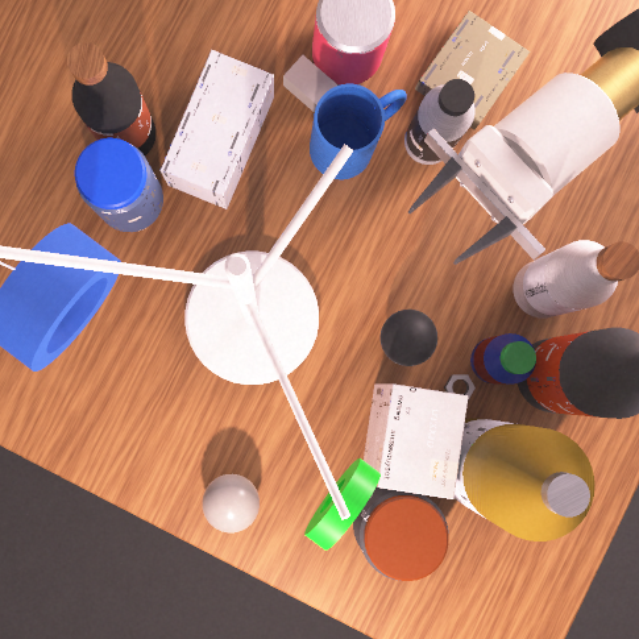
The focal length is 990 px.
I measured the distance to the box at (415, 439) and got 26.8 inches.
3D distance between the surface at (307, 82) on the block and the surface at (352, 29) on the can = 2.8 inches
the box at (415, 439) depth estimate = 26.8 inches
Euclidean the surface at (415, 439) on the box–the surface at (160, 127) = 13.3 inches
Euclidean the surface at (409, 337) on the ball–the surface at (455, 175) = 8.6 inches
